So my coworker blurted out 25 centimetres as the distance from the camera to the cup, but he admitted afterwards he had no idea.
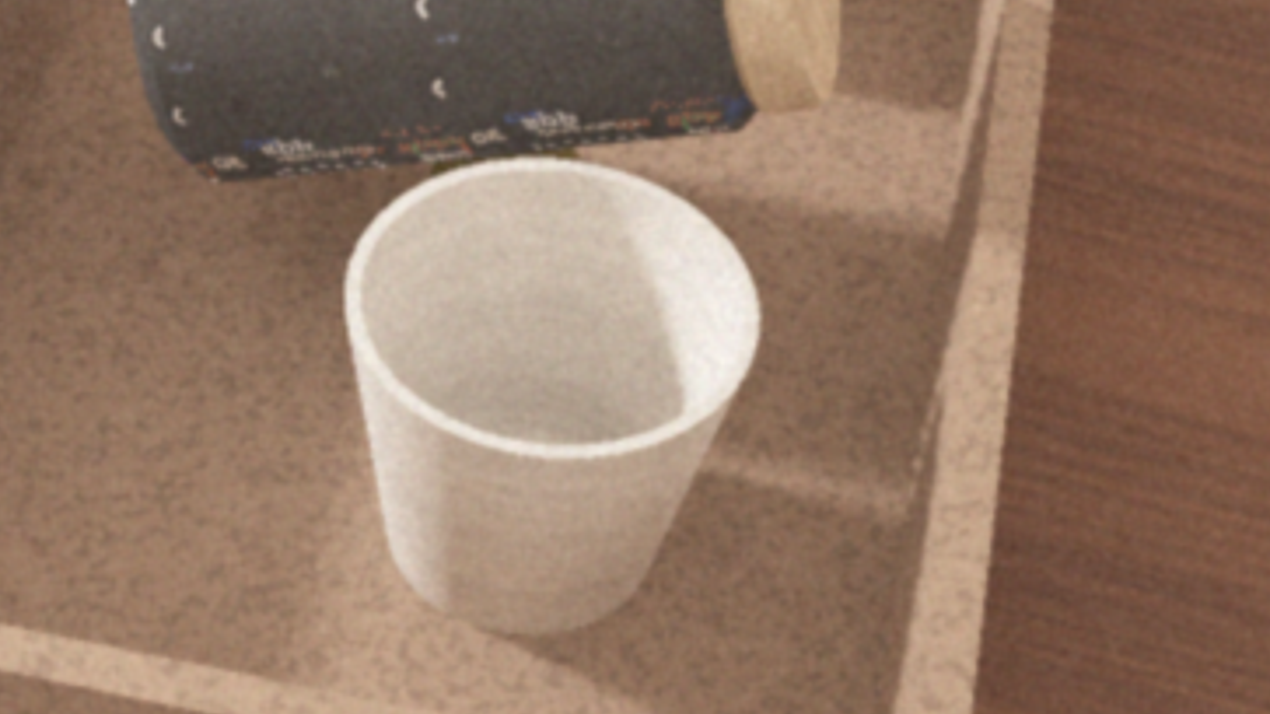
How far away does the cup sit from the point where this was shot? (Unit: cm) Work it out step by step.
Physical size ≈ 8.4 cm
Opposite edges: (348, 298), (695, 472)
Size in the image = √((695 - 348)² + (472 - 298)²) = 388 px
Focal length ≈ 3130 px
Distance = focal length × physical size / size in the image = 3130 × 8.4 / 388 = 67.8 cm
